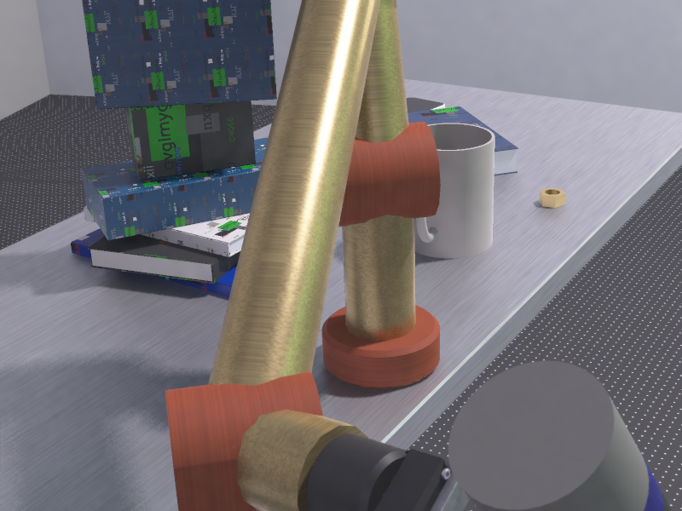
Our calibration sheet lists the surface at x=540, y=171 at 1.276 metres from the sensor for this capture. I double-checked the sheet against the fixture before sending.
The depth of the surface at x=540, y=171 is 1.276 metres.
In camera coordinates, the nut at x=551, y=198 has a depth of 1.167 metres.
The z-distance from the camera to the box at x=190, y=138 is 1.035 metres.
